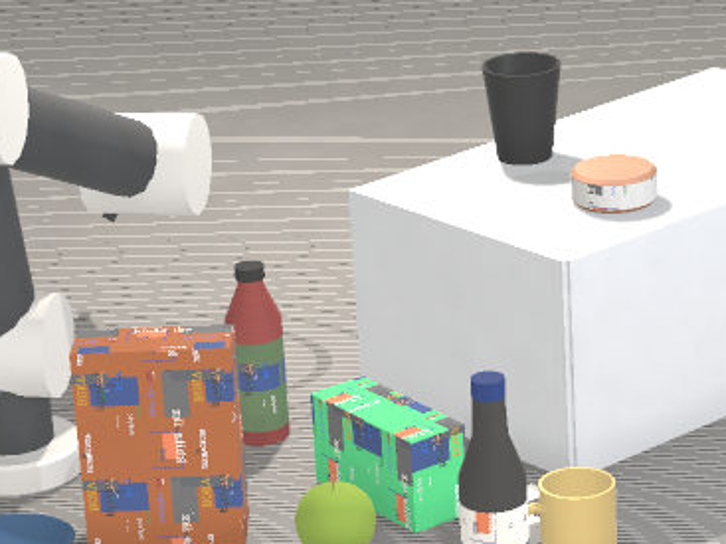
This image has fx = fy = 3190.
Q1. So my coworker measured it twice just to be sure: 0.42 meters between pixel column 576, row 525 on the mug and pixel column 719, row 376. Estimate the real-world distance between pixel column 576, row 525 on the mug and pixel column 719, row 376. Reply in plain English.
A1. 0.42 meters

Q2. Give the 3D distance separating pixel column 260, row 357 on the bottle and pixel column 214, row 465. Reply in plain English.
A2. Straight line: 0.25 meters.

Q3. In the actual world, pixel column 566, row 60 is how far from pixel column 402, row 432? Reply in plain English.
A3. Straight line: 1.58 meters.

